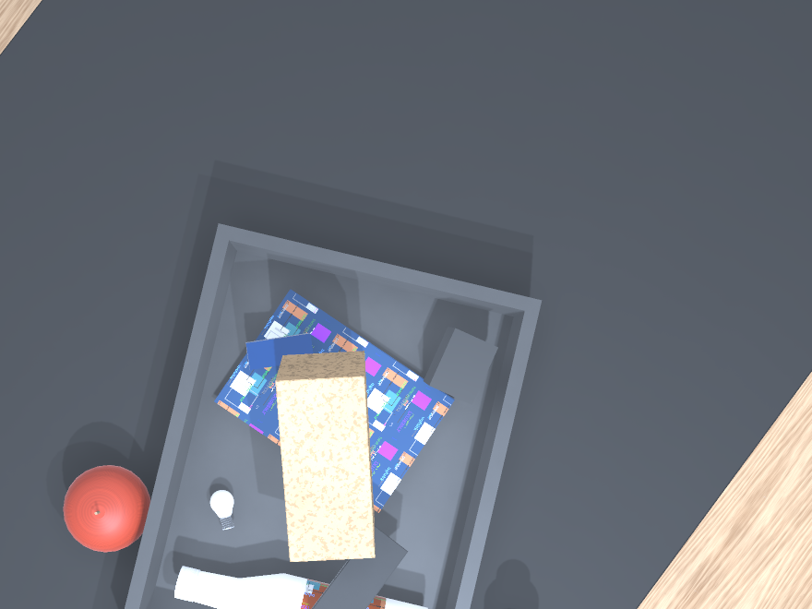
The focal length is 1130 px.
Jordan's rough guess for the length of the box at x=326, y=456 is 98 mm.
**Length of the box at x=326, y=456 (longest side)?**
approx. 175 mm

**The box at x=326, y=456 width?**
approx. 73 mm

